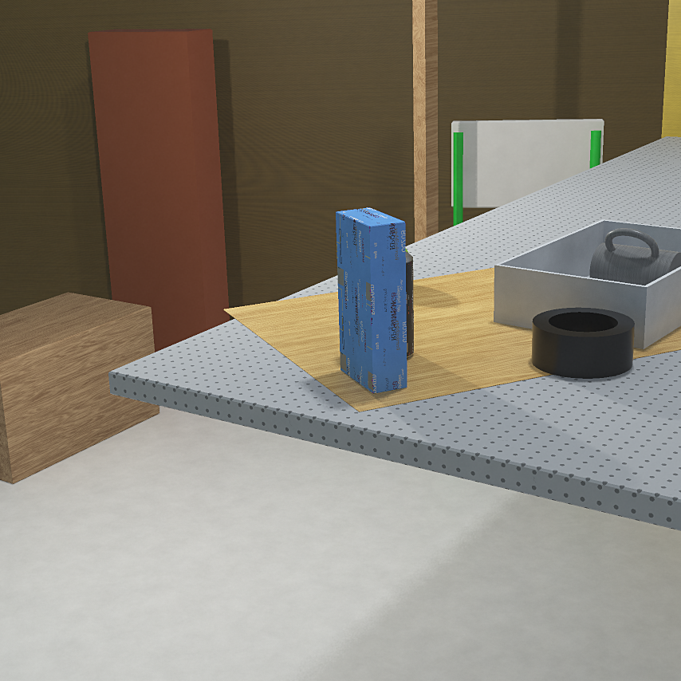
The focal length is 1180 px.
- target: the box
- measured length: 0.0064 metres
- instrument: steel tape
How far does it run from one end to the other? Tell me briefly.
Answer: 0.0064 metres can't be right. It looks like about 0.2 metres.
